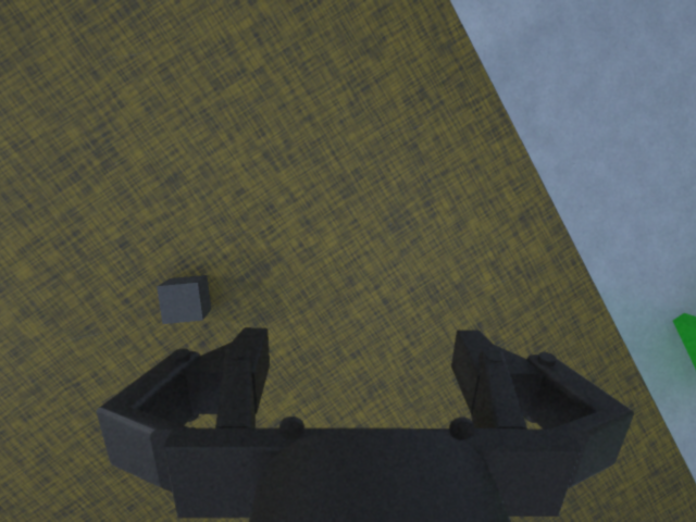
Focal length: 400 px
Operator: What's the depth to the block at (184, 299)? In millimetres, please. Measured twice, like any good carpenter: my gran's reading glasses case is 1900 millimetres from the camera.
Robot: ~329 millimetres
